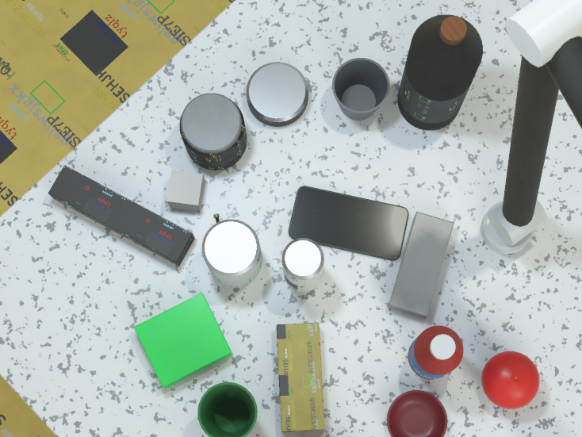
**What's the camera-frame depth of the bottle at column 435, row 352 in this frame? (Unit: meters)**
1.59 metres.

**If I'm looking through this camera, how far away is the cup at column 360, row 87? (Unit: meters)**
1.82 metres.

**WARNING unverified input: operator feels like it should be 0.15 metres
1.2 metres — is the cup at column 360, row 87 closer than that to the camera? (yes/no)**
No.

